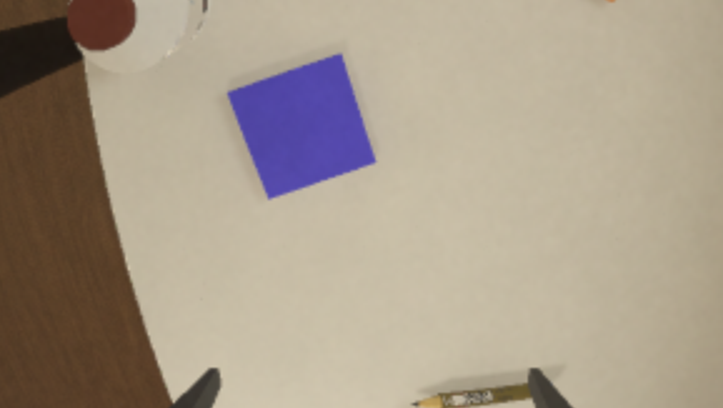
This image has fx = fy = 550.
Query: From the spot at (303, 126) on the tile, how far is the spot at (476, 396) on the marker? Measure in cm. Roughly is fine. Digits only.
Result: 30
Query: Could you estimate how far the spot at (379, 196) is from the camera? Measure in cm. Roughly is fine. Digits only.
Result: 41
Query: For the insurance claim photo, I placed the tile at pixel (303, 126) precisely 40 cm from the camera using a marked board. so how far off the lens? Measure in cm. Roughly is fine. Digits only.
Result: 40
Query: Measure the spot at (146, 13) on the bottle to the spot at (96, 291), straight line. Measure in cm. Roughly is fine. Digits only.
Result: 118
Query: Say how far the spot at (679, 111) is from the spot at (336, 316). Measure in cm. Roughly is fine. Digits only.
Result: 37
